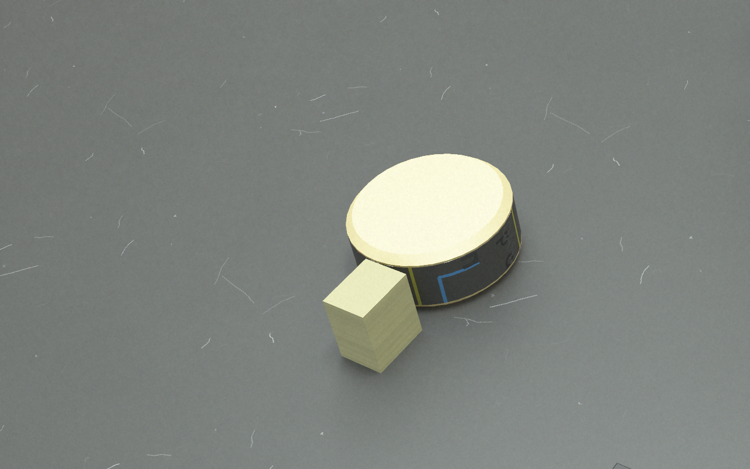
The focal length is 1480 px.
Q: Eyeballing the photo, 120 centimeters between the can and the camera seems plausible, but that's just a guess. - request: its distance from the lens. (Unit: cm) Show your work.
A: True span ~ 8.3 cm
Endpoints: (353, 250), (516, 209)
Span in pixels = sqrt((516 - 353)**2 + (250 - 209)**2) = 168 px
Distance = focal length * true span / span in pixels = 1480 * 8.3 / 168 = 73.1 cm
